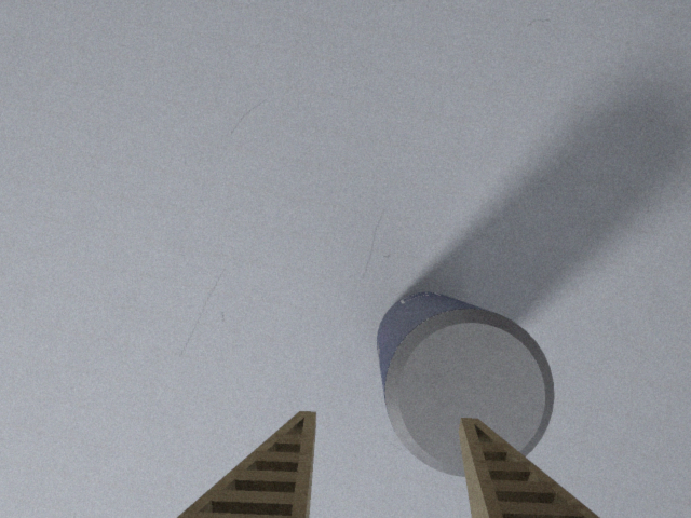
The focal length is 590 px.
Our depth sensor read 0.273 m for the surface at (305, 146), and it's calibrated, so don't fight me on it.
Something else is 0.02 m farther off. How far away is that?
0.293 m
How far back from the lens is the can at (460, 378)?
Approx. 0.156 m
